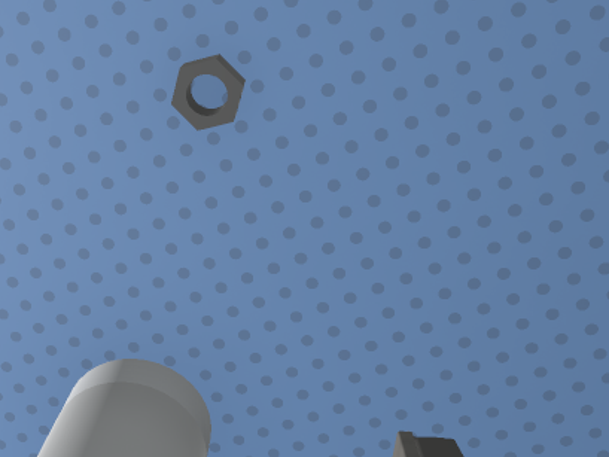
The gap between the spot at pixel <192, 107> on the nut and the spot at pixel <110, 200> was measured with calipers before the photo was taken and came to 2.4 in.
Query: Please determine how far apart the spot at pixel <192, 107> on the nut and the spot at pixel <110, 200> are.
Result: 2.4 in
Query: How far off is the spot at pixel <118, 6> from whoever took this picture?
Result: 11.7 in
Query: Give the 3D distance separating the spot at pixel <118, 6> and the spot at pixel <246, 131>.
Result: 2.9 in
